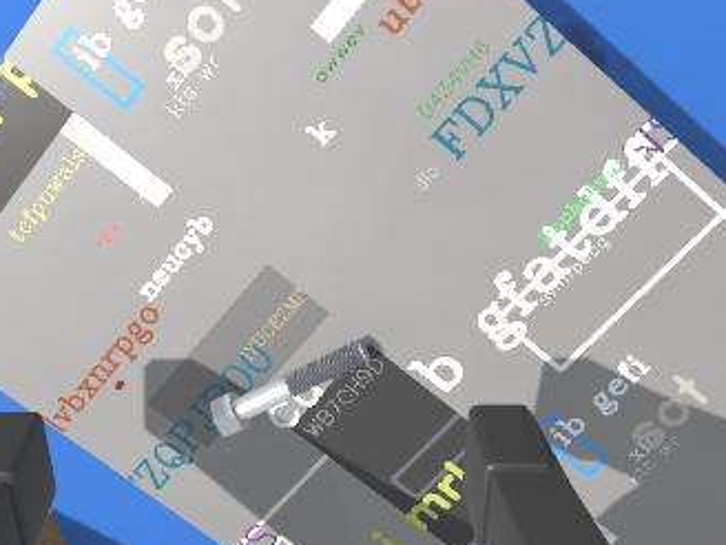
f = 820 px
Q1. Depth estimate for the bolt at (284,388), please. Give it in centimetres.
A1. Along the camera's viewing axis, the bolt at (284,388) is 16.7 cm out.

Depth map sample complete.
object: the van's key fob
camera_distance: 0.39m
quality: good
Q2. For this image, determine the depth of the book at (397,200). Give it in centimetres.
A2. The depth at the book at (397,200) is 15.9 cm.

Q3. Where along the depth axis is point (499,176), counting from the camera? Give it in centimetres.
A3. The depth at point (499,176) is 15.8 cm.

